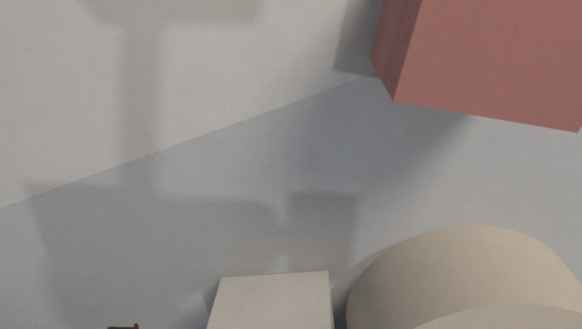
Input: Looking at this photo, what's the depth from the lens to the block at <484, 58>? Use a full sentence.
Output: The camera is separated from the block at <484, 58> by 10 centimeters.
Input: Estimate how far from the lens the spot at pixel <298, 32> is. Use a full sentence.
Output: The z-distance from the camera to the spot at pixel <298, 32> is 15 centimeters.
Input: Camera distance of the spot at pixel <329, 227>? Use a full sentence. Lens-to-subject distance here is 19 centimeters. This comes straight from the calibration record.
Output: In camera coordinates, the spot at pixel <329, 227> has a depth of 19 centimeters.
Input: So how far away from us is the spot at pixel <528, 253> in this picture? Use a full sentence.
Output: The spot at pixel <528, 253> is at a depth of 17 centimeters.
